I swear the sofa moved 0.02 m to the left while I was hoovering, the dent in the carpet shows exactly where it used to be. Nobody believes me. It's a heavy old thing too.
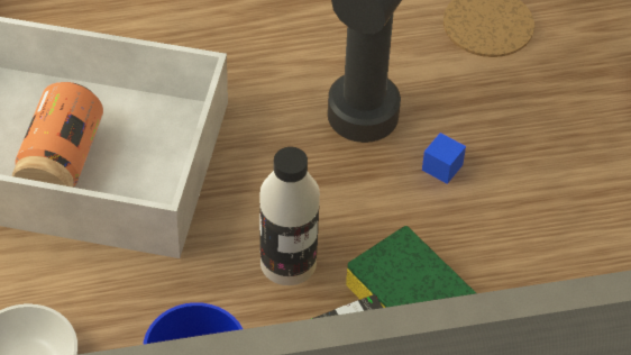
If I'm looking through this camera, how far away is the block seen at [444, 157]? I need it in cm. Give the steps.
True span ~ 3.7 cm
Endpoints: (427, 149), (459, 166)
Span in pixels = sqrt((459 - 427)**2 + (166 - 149)**2) = 36 px
Focal length ~ 1540 px
Depth = focal length * true span / span in pixels = 1540 * 3.7 / 36 = 158.3 cm
